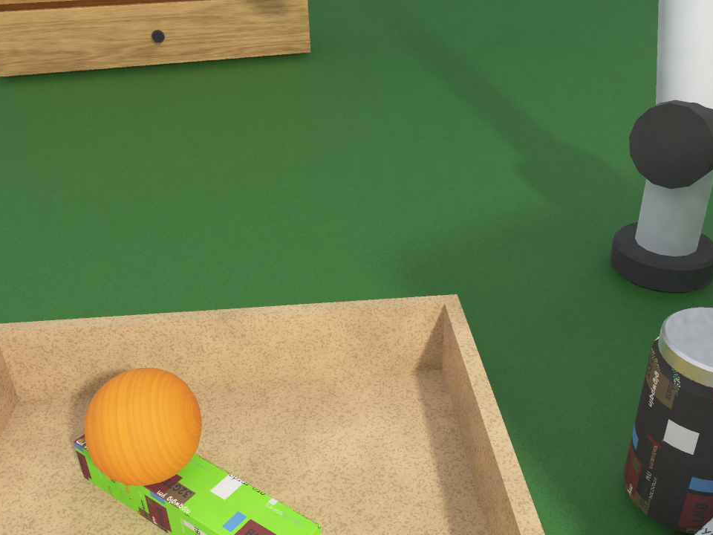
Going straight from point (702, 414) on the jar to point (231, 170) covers 81 cm.
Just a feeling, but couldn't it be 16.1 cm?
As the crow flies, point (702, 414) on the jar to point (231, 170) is 81 cm.
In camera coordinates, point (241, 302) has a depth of 76.4 cm.
